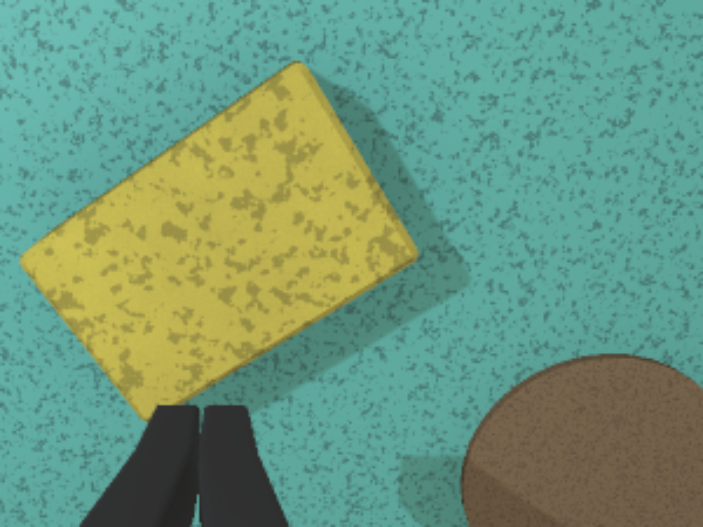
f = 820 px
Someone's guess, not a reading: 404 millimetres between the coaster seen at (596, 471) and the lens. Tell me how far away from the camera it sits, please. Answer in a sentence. I'd say 278 millimetres.
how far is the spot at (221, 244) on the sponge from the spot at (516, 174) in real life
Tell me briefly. Close to 93 millimetres.
